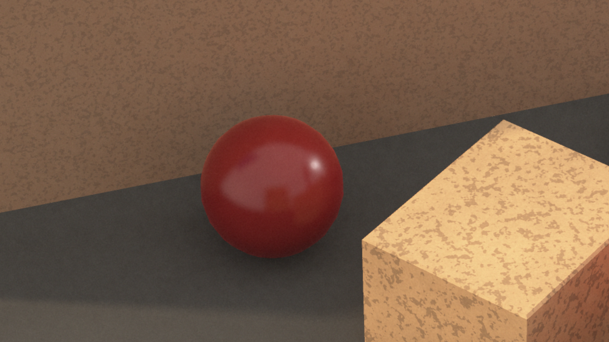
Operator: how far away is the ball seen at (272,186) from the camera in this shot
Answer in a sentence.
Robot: Along the camera's viewing axis, the ball seen at (272,186) is 31.4 in out.
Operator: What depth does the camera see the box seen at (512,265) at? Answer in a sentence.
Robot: The camera sees the box seen at (512,265) at a depth of 29.8 in.
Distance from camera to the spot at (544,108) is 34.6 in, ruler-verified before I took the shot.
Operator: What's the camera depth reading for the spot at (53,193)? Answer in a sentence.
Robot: The spot at (53,193) sits 33.4 in from the camera.
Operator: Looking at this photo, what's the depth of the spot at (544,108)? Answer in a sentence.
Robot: The spot at (544,108) is at a depth of 34.6 in.
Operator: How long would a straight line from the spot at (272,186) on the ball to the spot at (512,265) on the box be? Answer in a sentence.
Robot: From the spot at (272,186) on the ball to the spot at (512,265) on the box it is 3.2 in.
